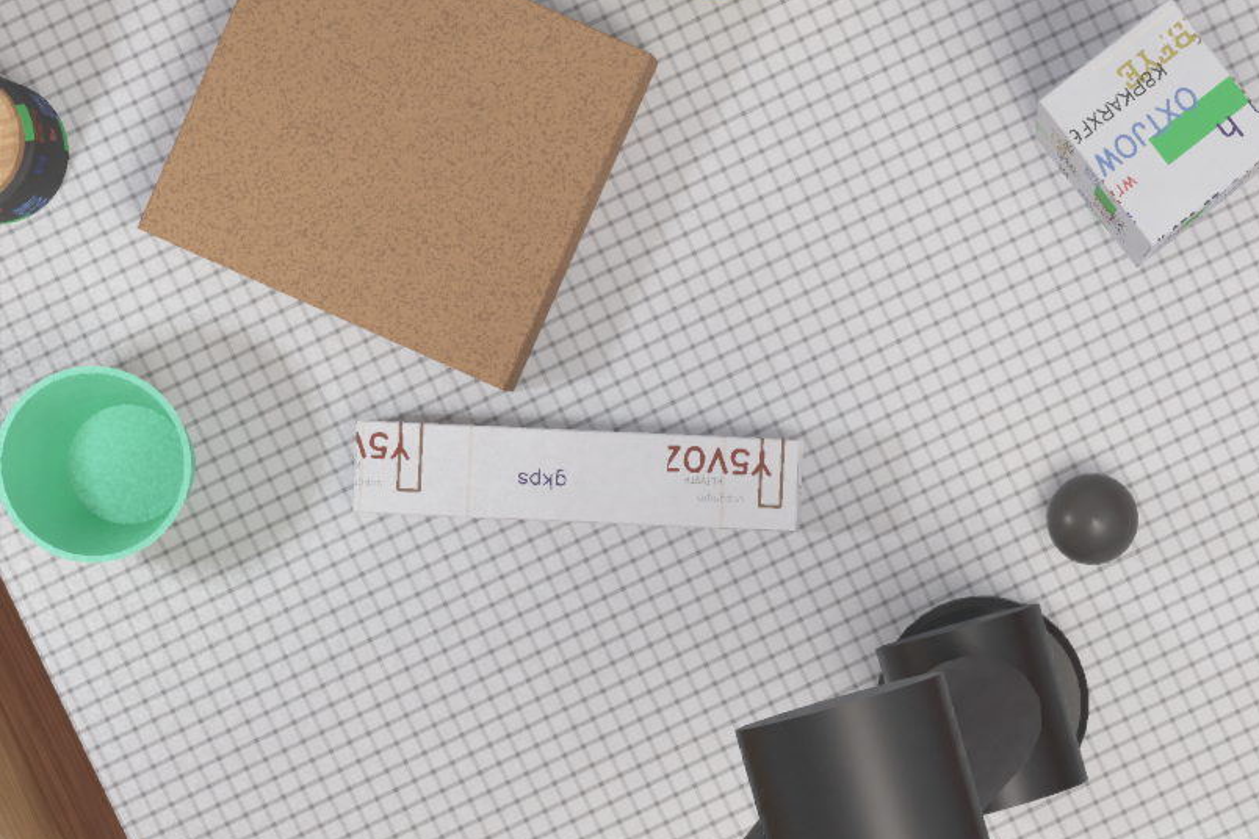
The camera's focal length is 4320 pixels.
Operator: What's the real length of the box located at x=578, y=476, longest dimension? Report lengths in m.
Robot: 0.2
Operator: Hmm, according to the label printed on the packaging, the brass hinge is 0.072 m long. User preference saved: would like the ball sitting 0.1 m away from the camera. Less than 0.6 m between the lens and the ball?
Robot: No.
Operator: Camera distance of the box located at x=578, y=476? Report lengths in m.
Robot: 2
